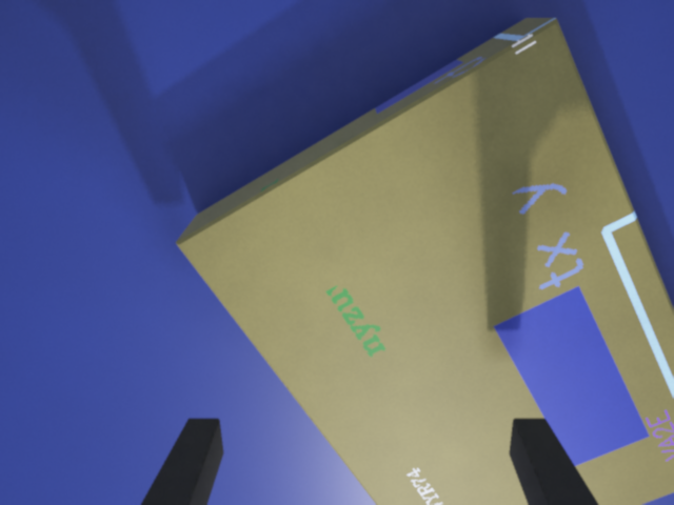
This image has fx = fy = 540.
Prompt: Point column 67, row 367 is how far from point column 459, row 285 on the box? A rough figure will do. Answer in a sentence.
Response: It's about 5 inches.

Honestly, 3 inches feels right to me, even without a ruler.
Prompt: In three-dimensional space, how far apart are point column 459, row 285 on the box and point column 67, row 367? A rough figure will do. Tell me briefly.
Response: 5 inches or so.

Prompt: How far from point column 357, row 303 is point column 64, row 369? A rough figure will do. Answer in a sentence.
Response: The distance is about 4 inches.

